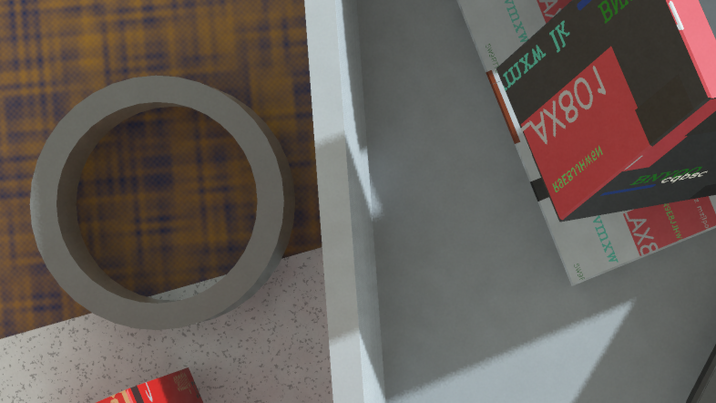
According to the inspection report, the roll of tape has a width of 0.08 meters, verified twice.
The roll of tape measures 0.08 meters across.
